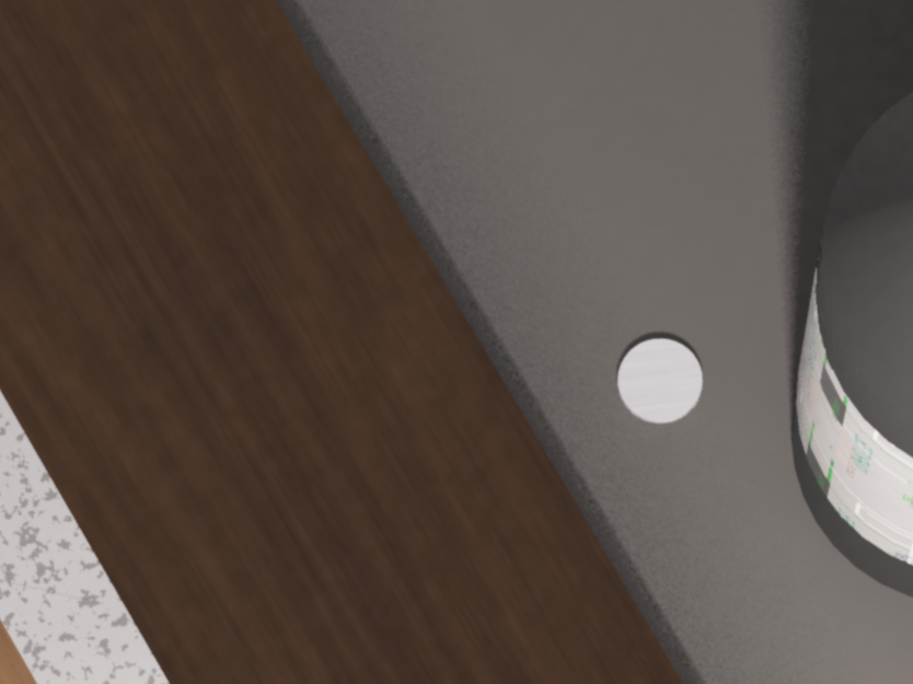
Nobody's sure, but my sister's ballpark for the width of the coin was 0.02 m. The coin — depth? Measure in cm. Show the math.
Actual span ≈ 1.9 cm
Edge pixels: (617, 380), (702, 380)
Span in pixels = 702 − 617 = 85 px
Focal length ≈ 6040 px
Distance = focal length × actual span ÷ span in pixels = 6040 × 1.9 ÷ 85 = 135.0 cm
